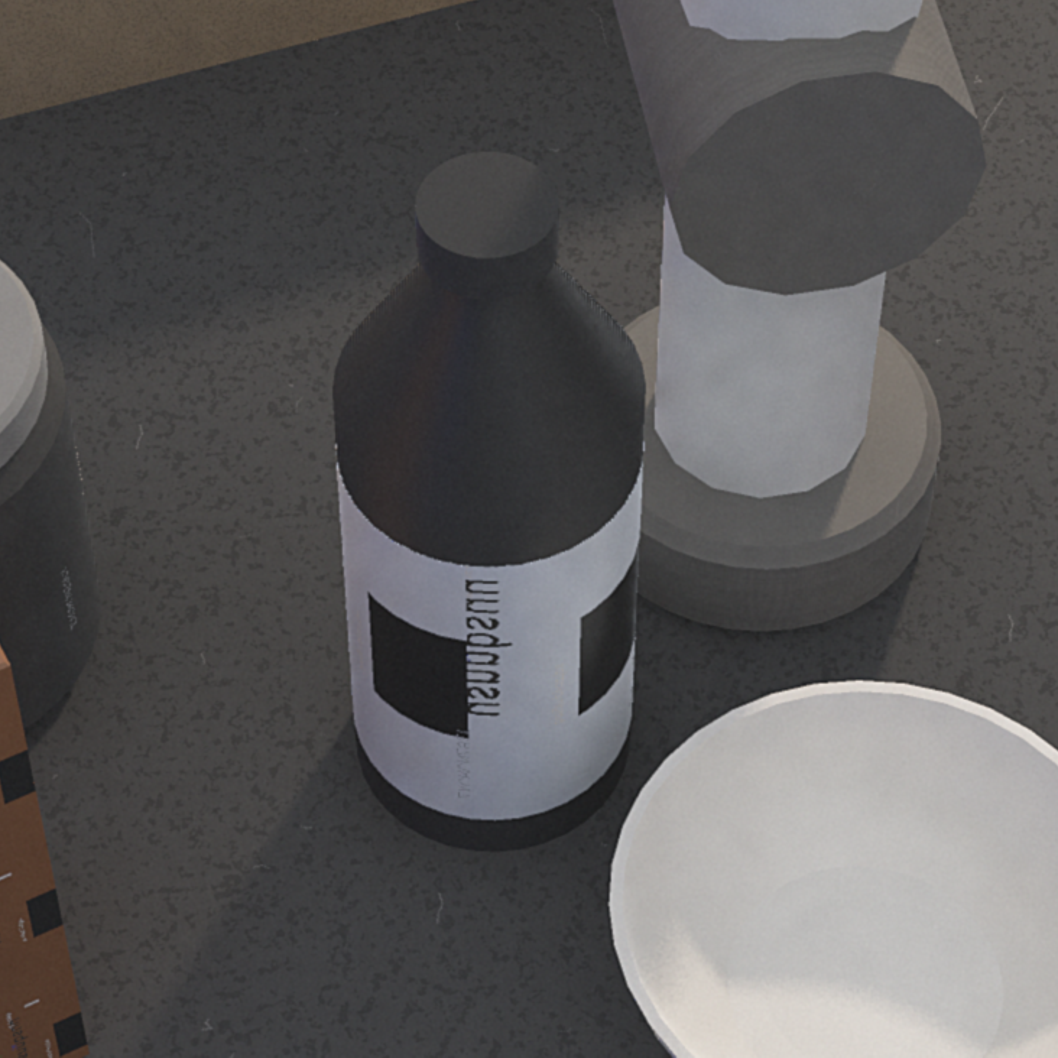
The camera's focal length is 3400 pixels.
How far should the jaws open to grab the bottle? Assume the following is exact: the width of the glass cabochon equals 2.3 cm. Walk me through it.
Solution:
Depth ~ 76.3 cm
Endpoints: (340, 501), (641, 501)
Apparent size = 641 - 340 = 301 px
True size = depth * apparent size / focal length = 76.3 * 301 / 3400 = 6.8 cm
